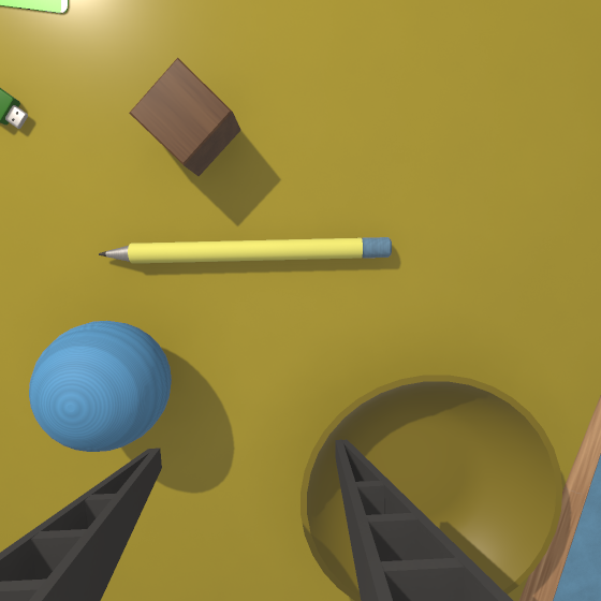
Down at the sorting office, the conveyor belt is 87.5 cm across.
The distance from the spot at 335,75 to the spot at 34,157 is 15 cm.
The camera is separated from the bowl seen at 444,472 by 22 cm.
